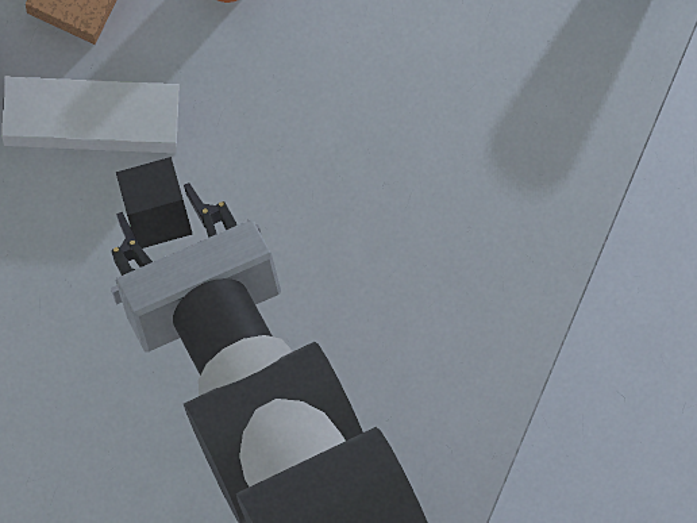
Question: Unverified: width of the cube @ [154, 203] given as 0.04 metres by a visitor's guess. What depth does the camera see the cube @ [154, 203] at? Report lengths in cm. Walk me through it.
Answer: Actual span ≈ 4.9 cm
Endpoints: (126, 211), (181, 195)
Apparent span = √((181 − 126)² + (211 − 195)²) = 57 px
Focal length ≈ 4000 px
Distance = focal length × actual span / apparent span = 4000 × 4.9 / 57 = 343.9 cm
